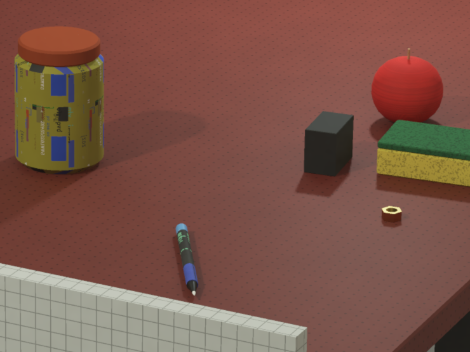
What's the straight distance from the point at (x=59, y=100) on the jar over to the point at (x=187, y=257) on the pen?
Approx. 0.25 meters.
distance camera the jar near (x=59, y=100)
Approx. 2.85 meters.
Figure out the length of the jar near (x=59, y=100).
Approx. 0.13 meters.
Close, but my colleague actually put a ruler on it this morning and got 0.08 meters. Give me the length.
0.08 meters.
